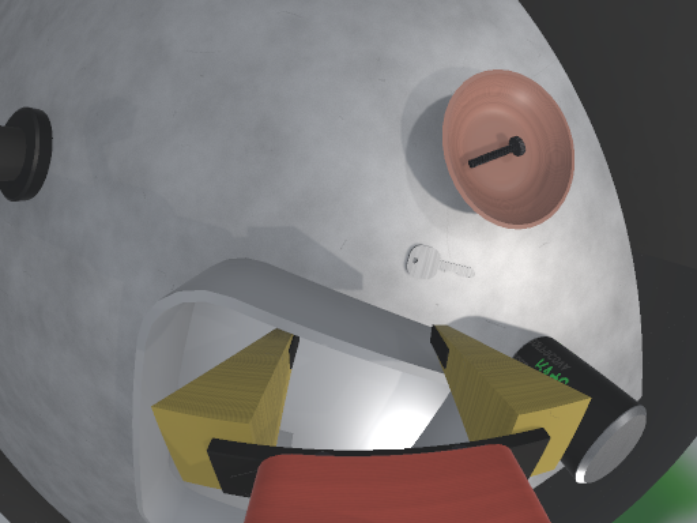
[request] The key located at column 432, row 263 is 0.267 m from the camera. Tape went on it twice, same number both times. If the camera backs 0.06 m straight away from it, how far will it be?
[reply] That would be 0.327 m.
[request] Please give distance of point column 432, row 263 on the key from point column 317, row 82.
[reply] 0.188 m
